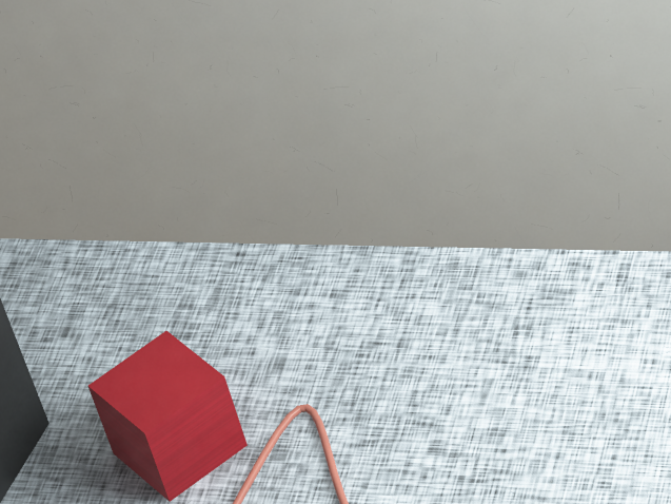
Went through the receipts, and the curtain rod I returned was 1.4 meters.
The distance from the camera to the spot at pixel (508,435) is 1.4 meters.
